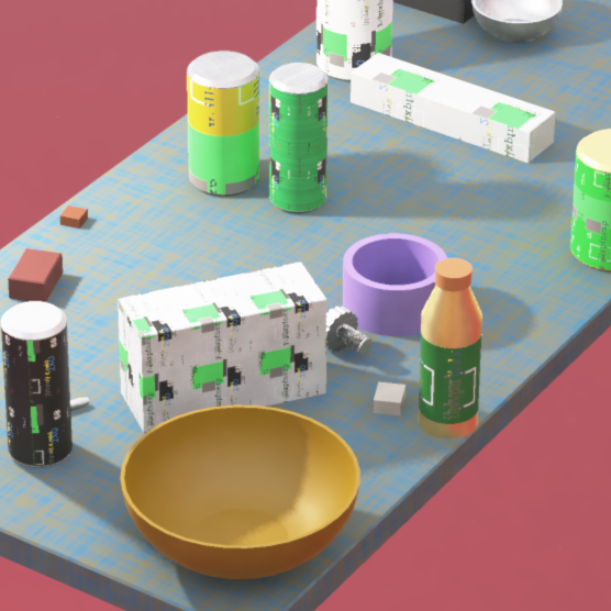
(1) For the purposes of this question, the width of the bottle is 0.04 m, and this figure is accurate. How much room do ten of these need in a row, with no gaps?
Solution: 0.4 m.
